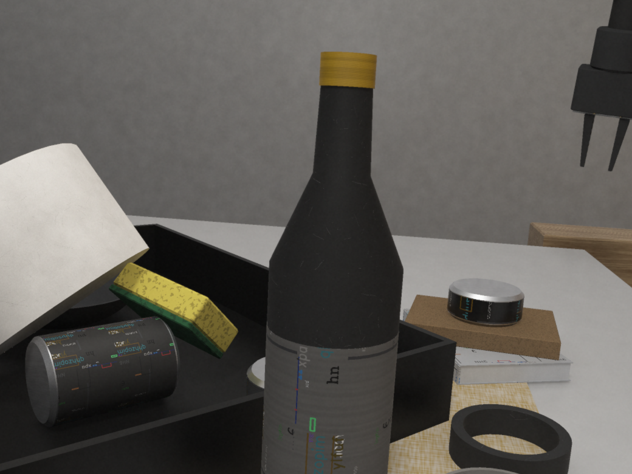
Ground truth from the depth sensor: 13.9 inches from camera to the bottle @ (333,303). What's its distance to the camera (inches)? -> 13.9 inches
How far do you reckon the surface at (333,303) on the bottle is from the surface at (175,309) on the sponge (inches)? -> 11.2 inches
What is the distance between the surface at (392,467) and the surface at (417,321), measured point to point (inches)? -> 10 inches
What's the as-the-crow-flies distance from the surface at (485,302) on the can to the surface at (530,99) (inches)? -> 137.2 inches
